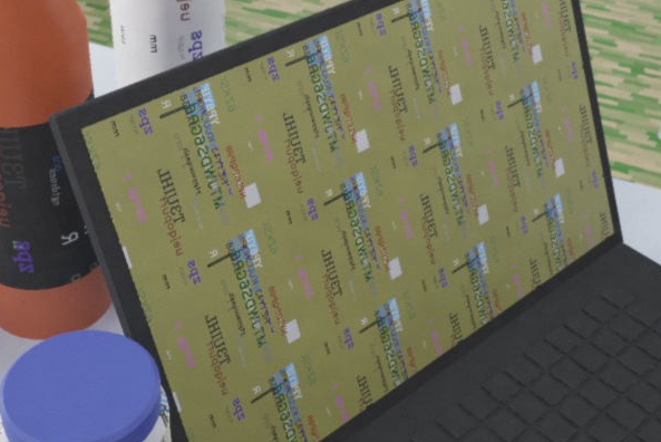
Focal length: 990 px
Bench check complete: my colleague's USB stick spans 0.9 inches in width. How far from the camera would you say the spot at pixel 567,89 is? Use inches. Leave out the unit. 24
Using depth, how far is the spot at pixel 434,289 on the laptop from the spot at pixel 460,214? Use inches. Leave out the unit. 1.8
